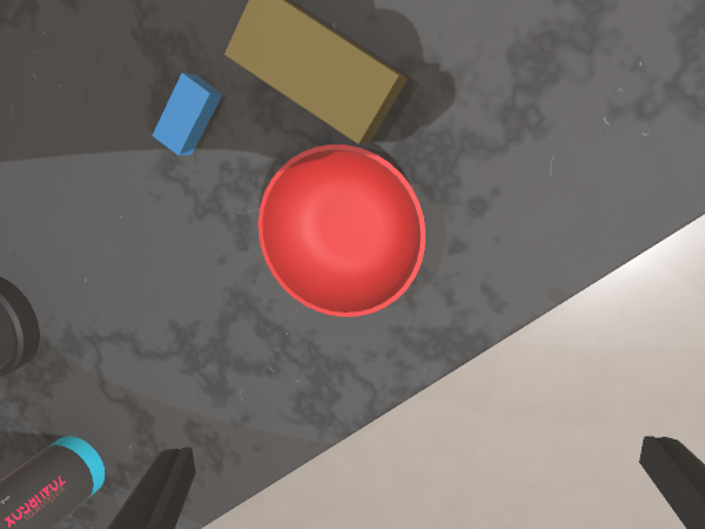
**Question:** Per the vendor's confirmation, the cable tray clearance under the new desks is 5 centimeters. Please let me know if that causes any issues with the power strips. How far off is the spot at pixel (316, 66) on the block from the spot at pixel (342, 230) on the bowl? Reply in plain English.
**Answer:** I get 10.7 centimeters.

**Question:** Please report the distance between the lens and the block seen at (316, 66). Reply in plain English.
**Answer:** Approximately 32.7 centimeters.

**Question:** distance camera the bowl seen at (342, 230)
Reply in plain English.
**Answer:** Estimated at 37.5 centimeters.

